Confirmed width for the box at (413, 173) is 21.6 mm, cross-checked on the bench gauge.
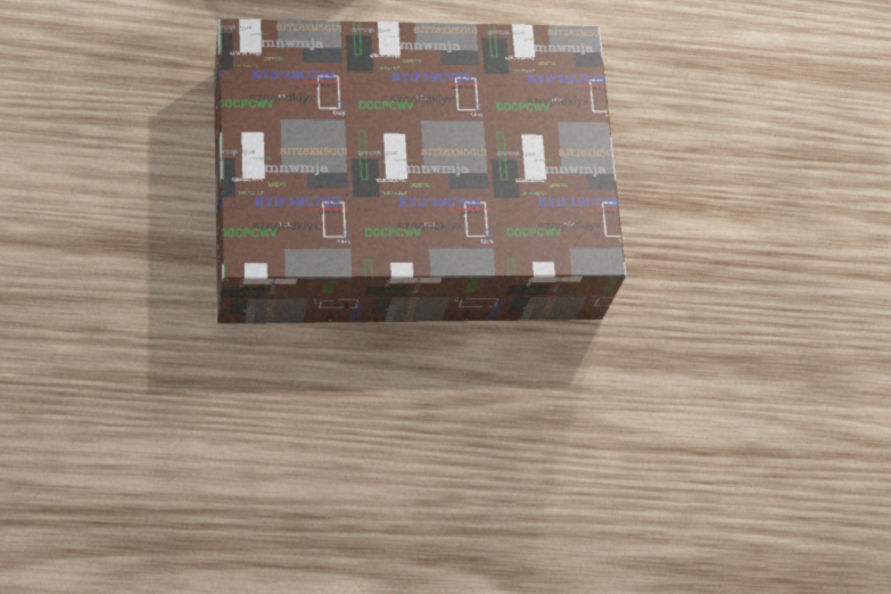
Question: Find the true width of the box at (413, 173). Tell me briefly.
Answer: That 21.6 mm doesn't fit this picture. I'd estimate 21.6 cm.

